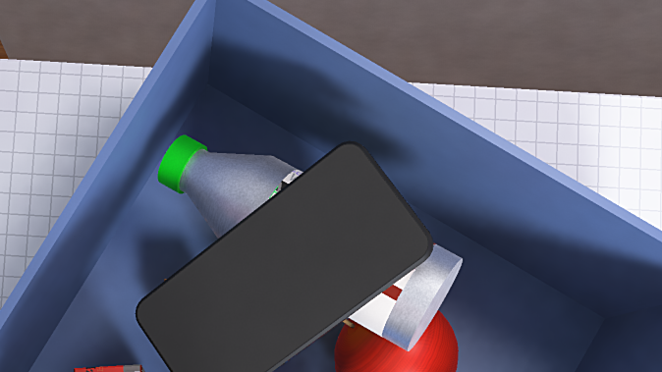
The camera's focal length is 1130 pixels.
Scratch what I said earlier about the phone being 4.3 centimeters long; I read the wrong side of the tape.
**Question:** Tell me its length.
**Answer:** 14.8 centimeters

